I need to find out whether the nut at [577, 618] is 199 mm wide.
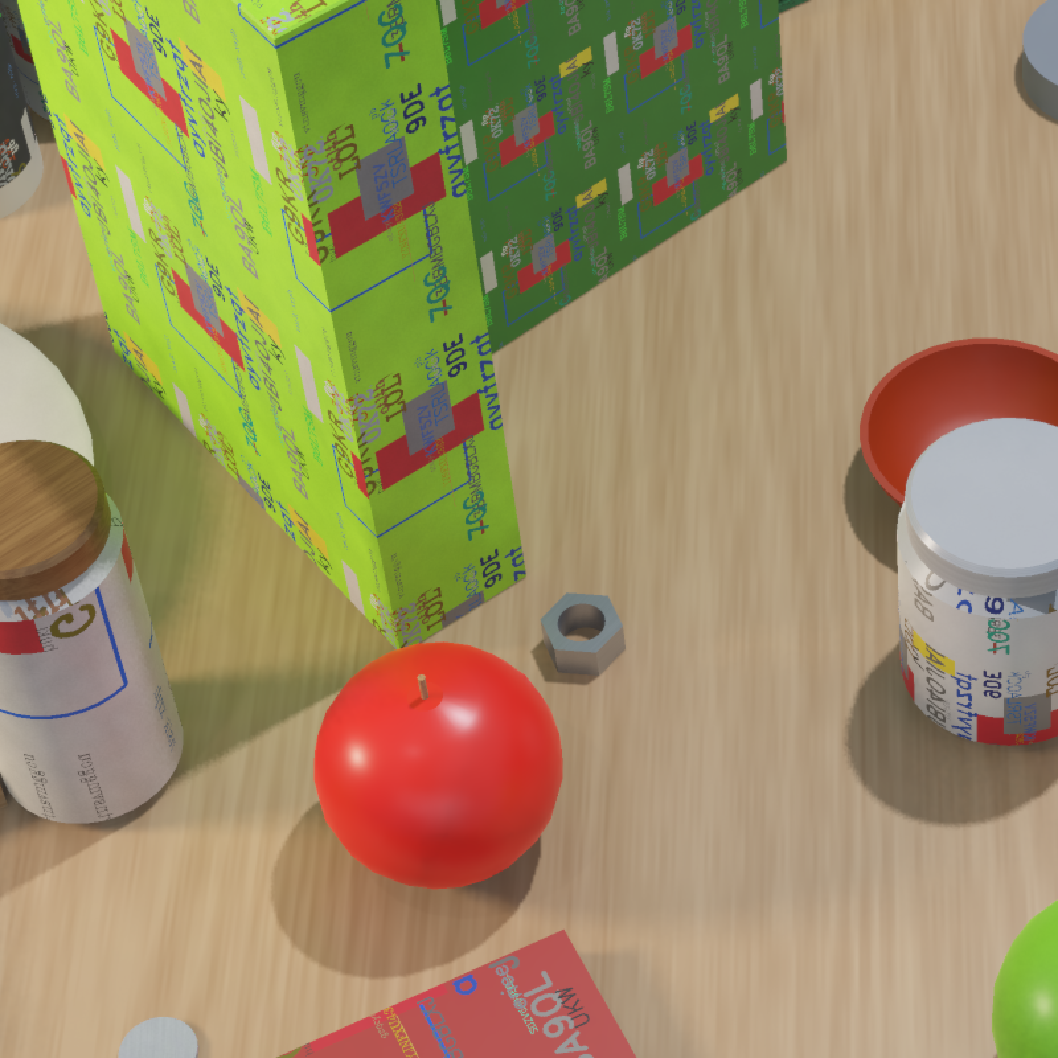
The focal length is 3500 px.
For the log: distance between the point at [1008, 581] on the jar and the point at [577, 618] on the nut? around 183 mm
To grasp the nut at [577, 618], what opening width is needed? around 28 mm
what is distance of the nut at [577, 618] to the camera around 1247 mm
